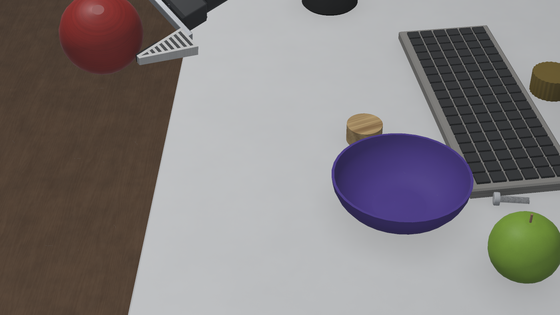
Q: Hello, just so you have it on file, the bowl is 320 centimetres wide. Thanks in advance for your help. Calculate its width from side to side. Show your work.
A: 320 centimetres can't be right, so I'll go by the picture.
Depth ≈ 102.1 cm
Edges: (332, 180), (473, 187)
Size in pixels = √((473 − 332)² + (187 − 180)²) = 141 px
Focal length ≈ 930 px
True size = depth × size in pixels / focal length = 102.1 × 141 / 930 = 15.5 cm
